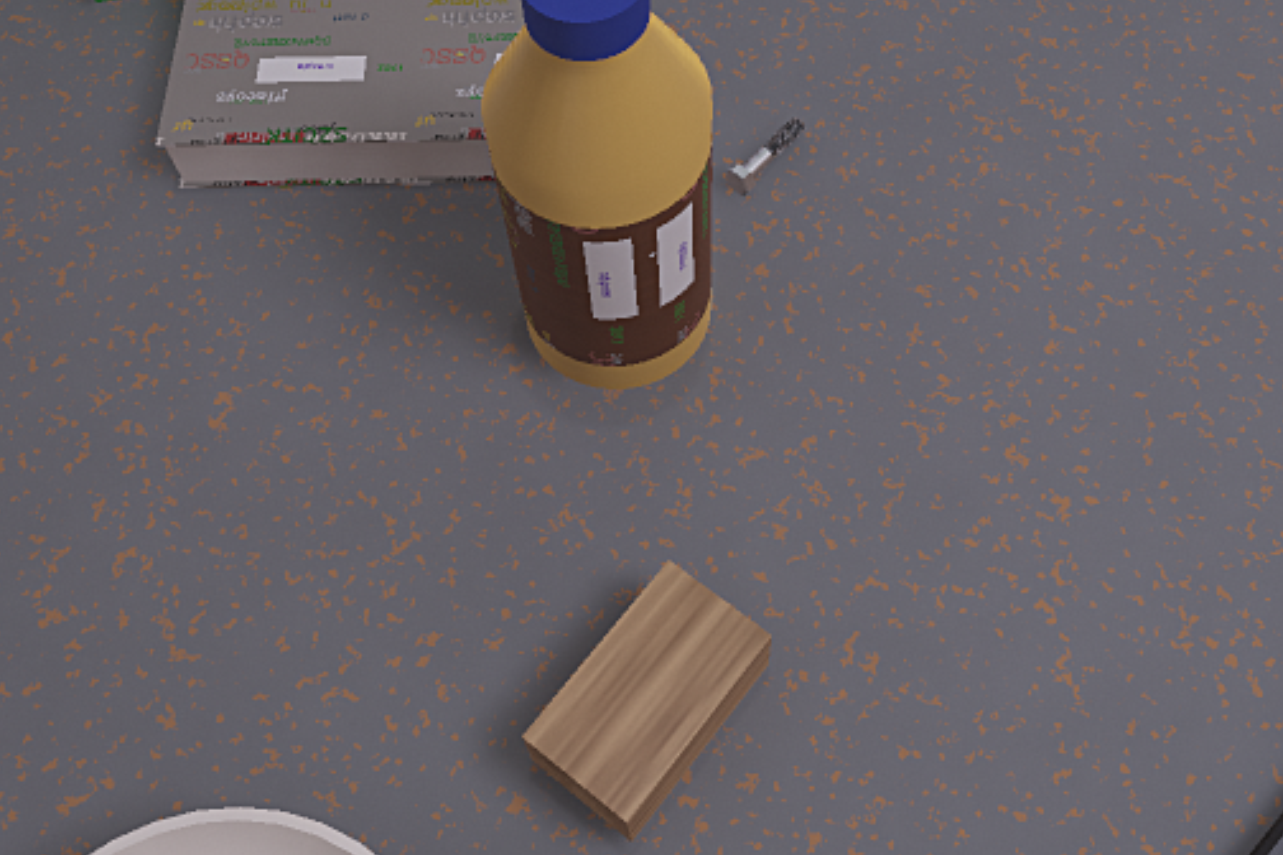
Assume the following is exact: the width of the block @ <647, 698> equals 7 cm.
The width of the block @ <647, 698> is 7 cm.
